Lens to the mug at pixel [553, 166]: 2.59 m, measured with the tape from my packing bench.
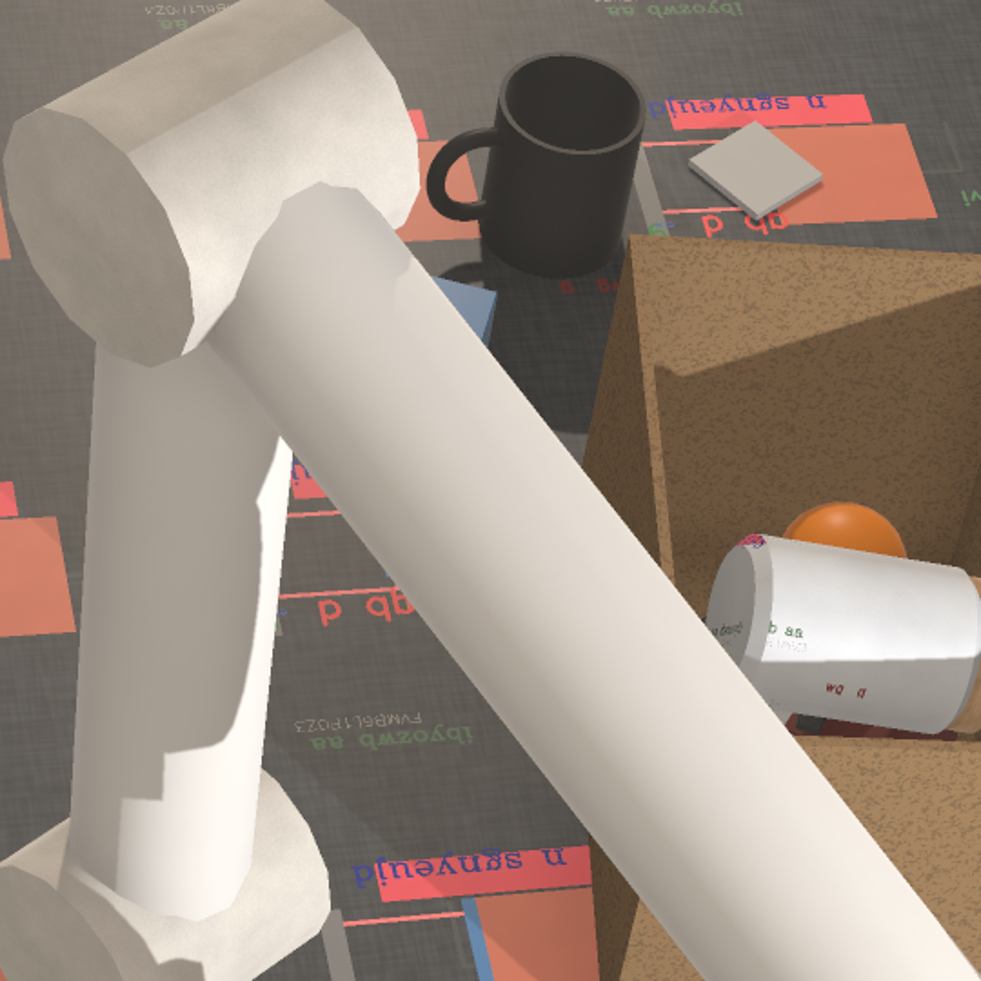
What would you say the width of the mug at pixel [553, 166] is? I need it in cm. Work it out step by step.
Depth ≈ 259.0 cm (given)
Edges: (491, 250), (624, 74)
Span in pixels = sqrt((624 - 491)^2 + (250 - 74)^2) = 221 px
Focal length ≈ 4570 px
Physical span = depth * span in pixels / focal length = 259.0 * 221 / 4570 = 12.5 cm
